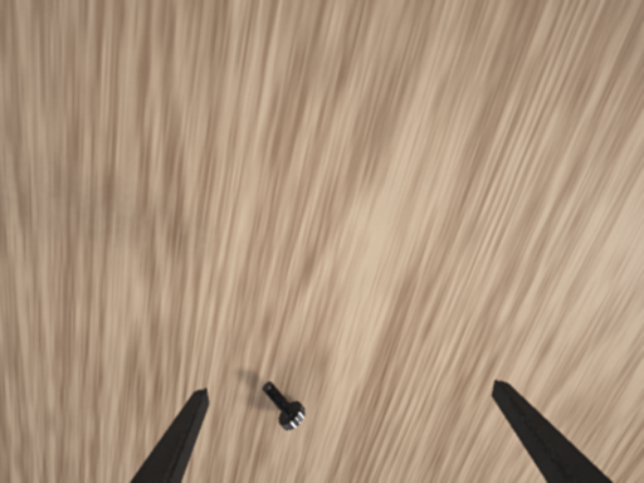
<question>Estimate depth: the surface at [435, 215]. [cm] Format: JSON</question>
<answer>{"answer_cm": 15.6}</answer>
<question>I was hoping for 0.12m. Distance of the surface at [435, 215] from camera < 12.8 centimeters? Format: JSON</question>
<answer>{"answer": false}</answer>
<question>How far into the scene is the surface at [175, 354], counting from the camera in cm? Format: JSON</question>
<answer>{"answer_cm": 17.5}</answer>
